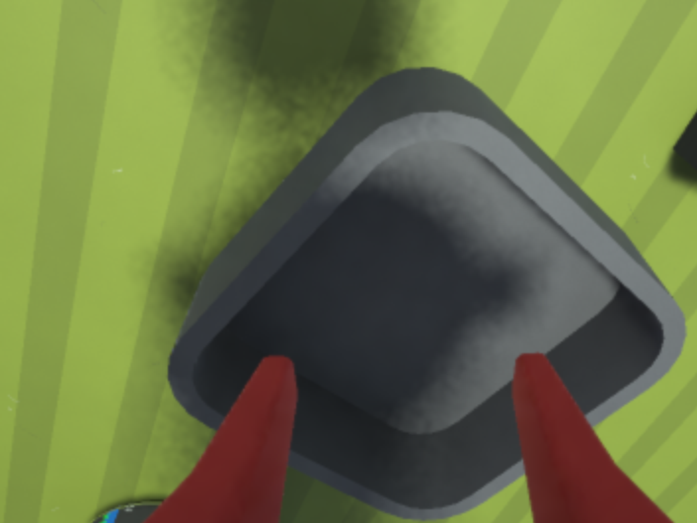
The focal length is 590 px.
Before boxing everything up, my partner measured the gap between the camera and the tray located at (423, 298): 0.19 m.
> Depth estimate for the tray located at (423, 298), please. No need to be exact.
The distance from the camera to the tray located at (423, 298) is 0.19 m.
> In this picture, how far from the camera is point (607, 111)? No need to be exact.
The depth of point (607, 111) is 0.16 m.
